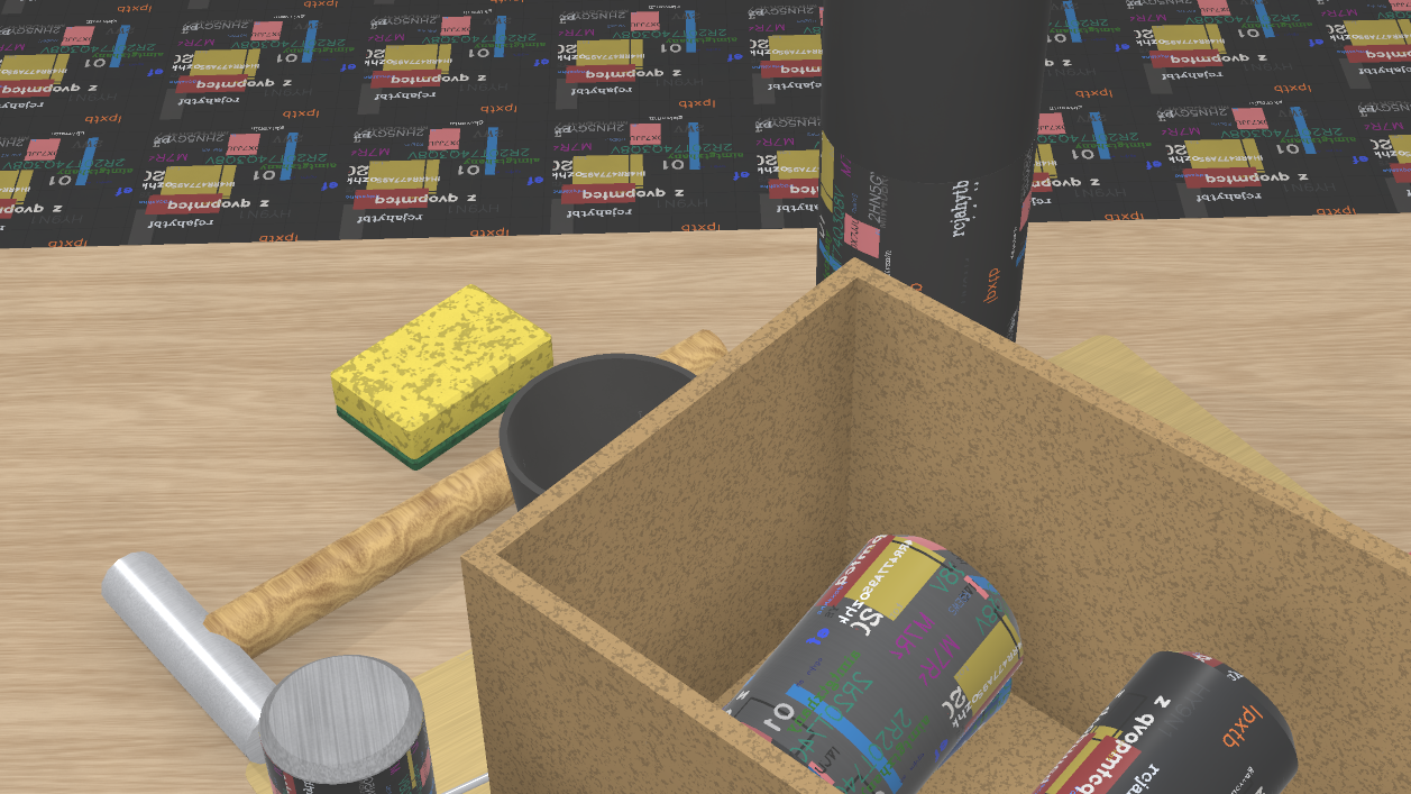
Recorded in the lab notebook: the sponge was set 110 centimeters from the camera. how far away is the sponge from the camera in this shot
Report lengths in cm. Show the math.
Distance = 110.0 cm (given)
There's nothing to calculate: the depth is 110.0 cm.
